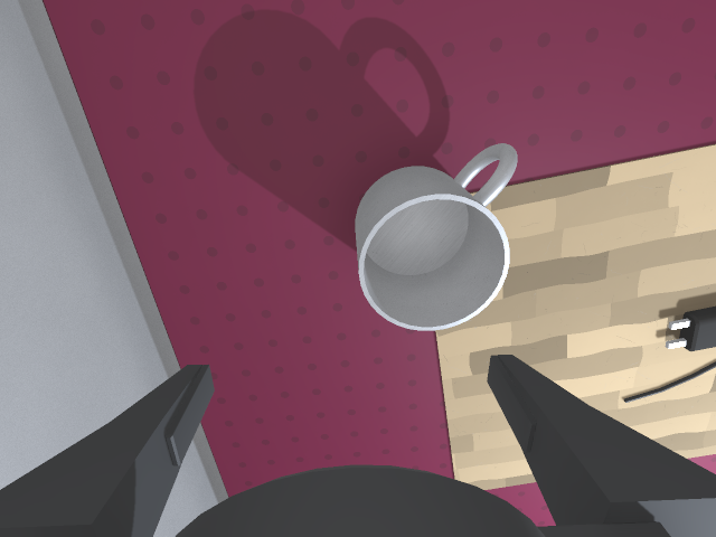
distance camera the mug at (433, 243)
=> 306 millimeters
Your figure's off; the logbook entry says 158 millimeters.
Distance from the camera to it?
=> 158 millimeters
